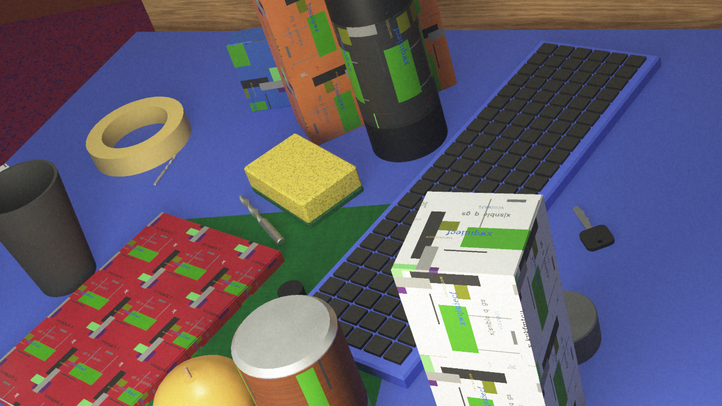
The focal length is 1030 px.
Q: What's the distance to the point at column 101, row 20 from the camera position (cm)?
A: 362.1 centimeters
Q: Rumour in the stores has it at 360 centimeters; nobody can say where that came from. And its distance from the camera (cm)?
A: 362.1 centimeters
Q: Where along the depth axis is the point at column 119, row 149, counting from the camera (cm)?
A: 109.1 centimeters
